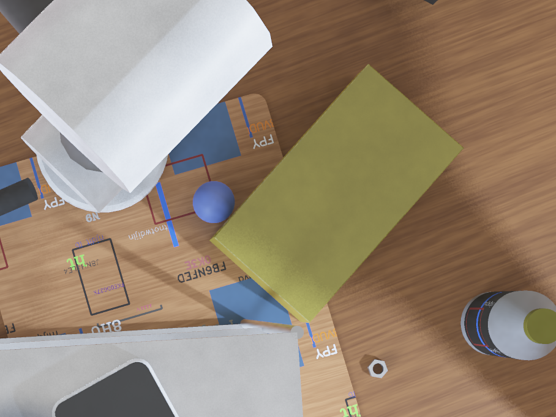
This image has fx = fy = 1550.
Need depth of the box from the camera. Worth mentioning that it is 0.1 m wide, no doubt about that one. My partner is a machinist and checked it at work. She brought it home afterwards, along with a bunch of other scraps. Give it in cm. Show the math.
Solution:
Actual size ≈ 10.0 cm, as given
Endpoints: (288, 151), (384, 237)
Size in the image = √((384 − 288)² + (237 − 151)²) = 129 px
Distance = focal length × actual size ÷ size in the image = 1550 × 10.0 ÷ 129 = 120.2 cm
